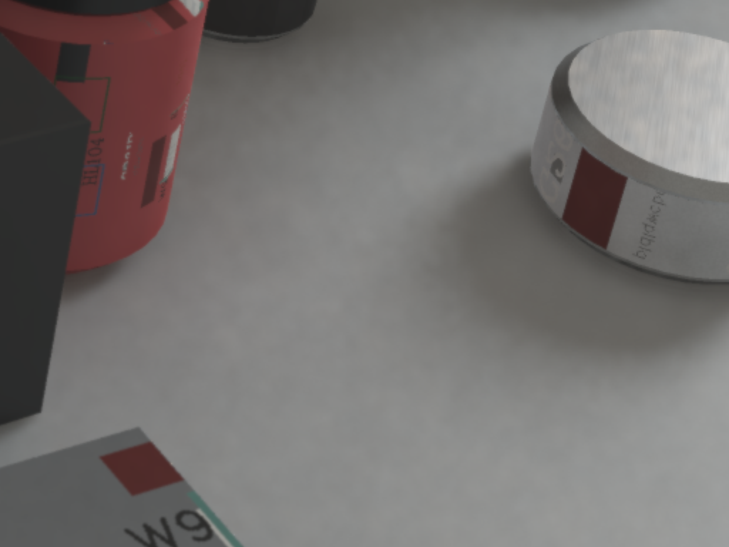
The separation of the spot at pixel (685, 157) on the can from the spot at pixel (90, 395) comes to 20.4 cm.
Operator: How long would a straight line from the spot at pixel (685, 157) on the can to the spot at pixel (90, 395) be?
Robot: 20.4 cm
